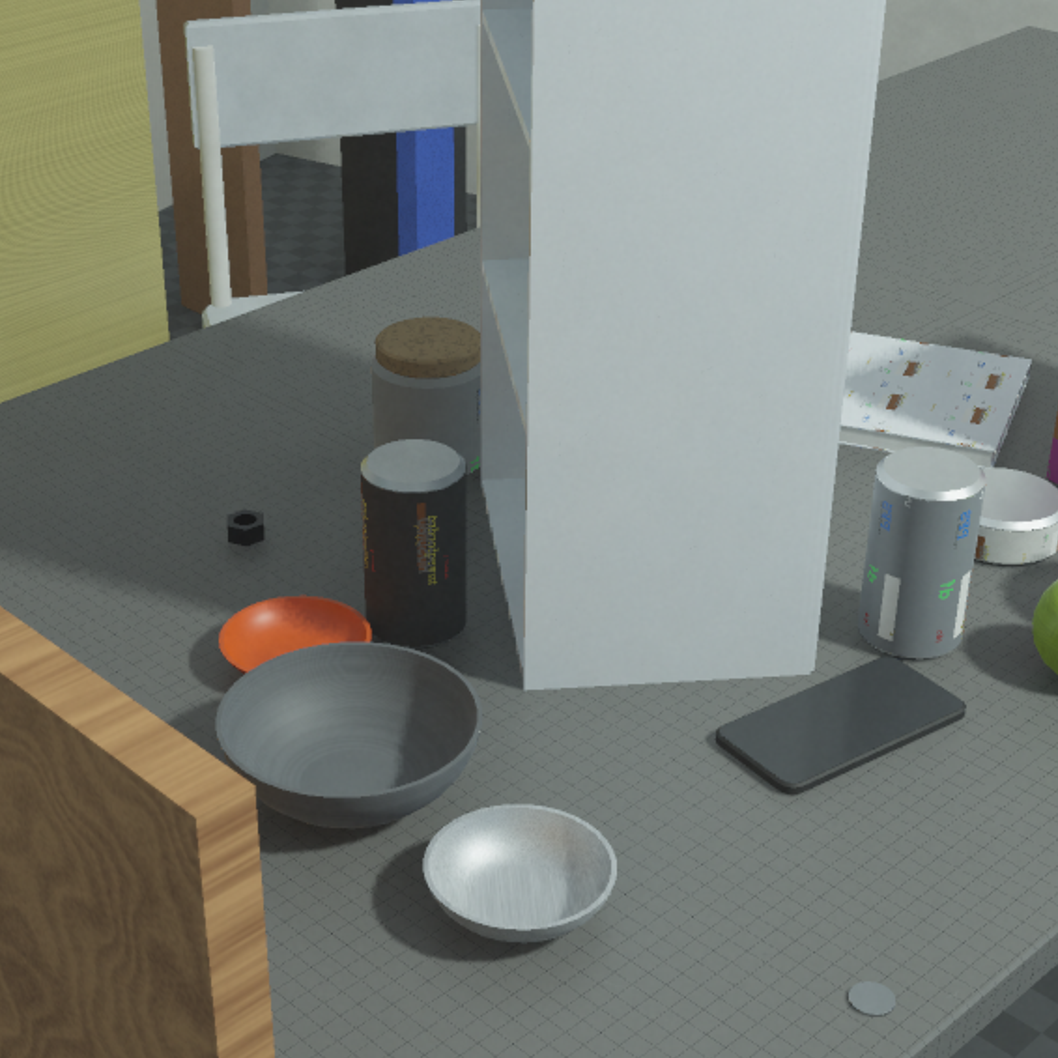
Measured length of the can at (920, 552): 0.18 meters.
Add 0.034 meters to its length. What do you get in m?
0.214 meters.

